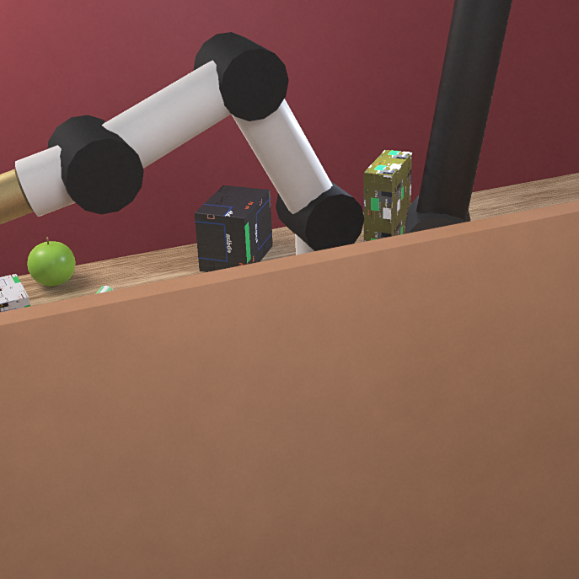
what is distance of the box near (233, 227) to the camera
About 138.4 cm
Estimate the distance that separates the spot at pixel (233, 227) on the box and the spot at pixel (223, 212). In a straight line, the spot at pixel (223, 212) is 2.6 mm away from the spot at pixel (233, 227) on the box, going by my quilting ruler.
About 2.6 cm, going by the photo. Is 2.6 mm a typo?
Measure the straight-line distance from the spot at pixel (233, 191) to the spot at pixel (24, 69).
About 48.2 cm
